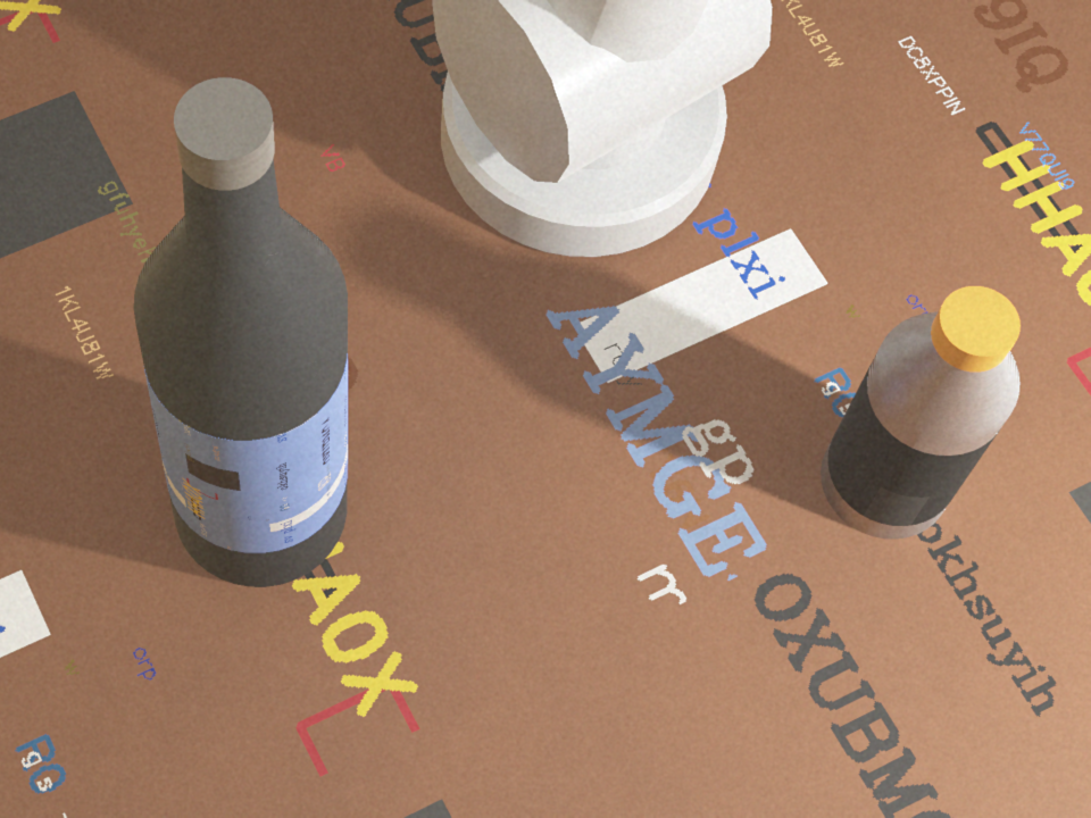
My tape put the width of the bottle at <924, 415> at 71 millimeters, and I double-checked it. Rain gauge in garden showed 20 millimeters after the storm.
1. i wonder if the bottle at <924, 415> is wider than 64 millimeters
yes
